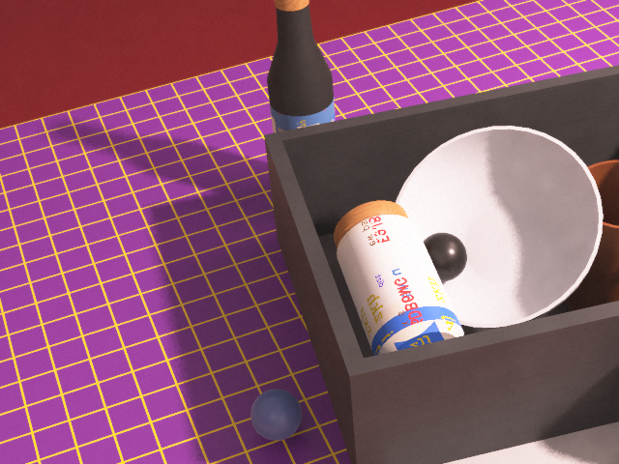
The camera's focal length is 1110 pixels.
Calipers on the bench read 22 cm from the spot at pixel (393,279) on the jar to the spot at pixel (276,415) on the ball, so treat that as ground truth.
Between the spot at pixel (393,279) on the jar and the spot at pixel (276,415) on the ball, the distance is 22 cm.
